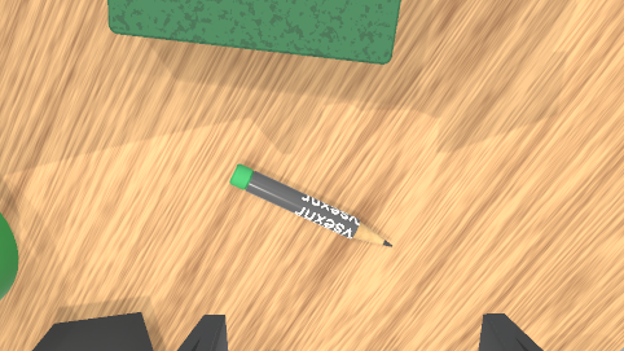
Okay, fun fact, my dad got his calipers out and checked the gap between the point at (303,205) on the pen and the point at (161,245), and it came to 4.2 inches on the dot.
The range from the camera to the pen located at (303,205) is 12 inches.
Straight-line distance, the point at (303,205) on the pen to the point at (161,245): 4.2 inches.
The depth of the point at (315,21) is 9.5 inches.
